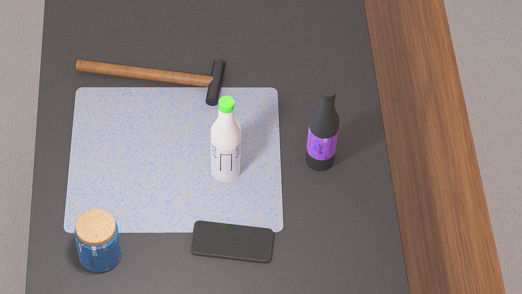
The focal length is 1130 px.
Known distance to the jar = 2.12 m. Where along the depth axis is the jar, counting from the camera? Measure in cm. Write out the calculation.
Depth = 212.0 cm (your figure)
So the depth is 212.0 cm.
